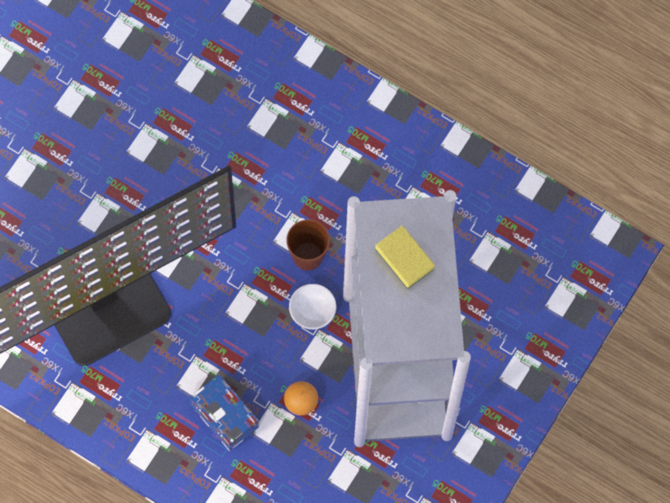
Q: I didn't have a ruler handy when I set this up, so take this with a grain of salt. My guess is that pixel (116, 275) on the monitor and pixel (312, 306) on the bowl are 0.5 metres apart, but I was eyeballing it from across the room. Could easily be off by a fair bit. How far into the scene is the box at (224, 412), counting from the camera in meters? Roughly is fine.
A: The camera is 5.3 metres from the box at (224, 412).
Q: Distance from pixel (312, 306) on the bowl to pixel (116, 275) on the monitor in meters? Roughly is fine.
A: Somewhere around 0.4 metres.
